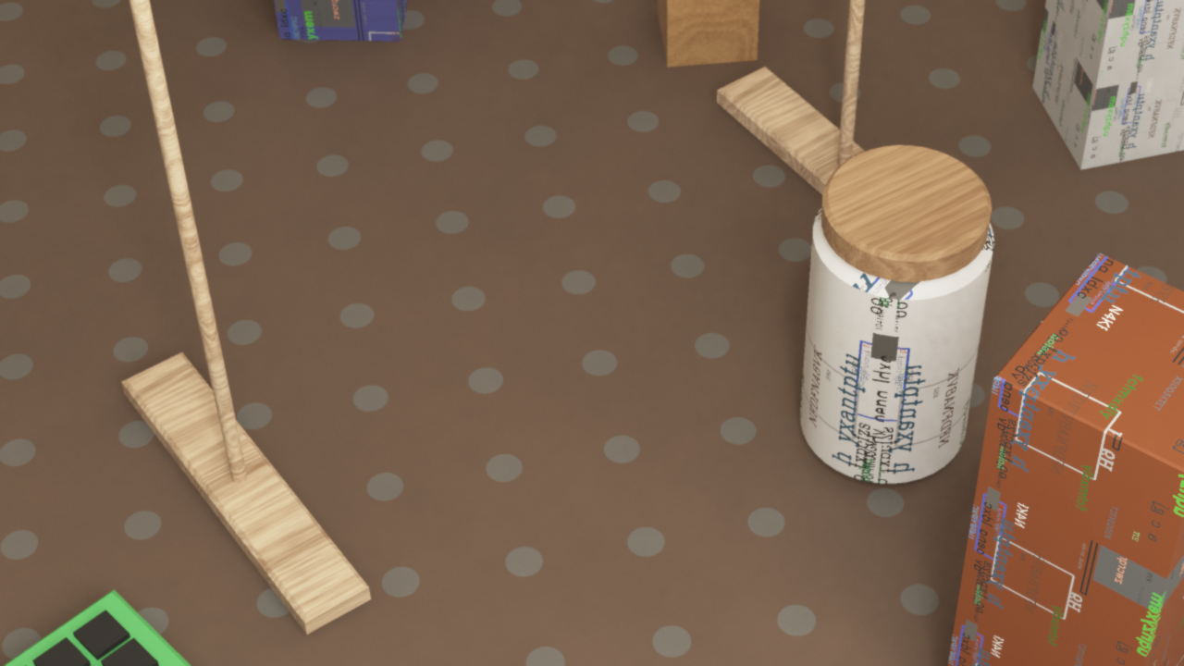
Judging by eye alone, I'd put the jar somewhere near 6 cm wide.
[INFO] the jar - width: 6.9 cm.
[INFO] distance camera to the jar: 88.5 cm.
